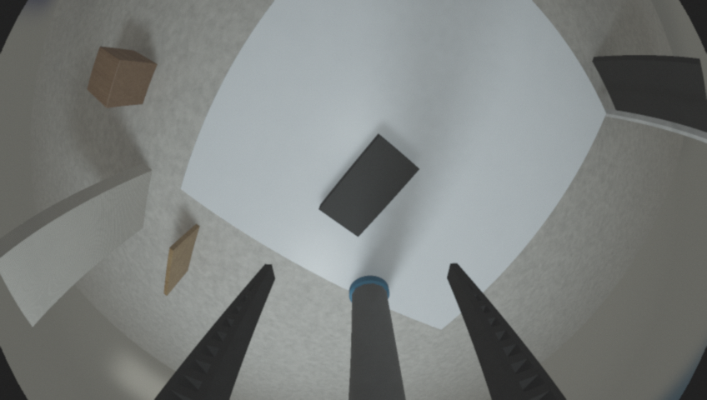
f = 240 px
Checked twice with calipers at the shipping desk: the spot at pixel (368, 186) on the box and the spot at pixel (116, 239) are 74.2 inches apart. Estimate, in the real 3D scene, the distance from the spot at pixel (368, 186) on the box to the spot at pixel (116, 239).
74.2 inches
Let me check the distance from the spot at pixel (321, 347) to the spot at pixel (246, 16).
Straight line: 101.5 inches.
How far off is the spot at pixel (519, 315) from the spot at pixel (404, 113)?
100.9 inches
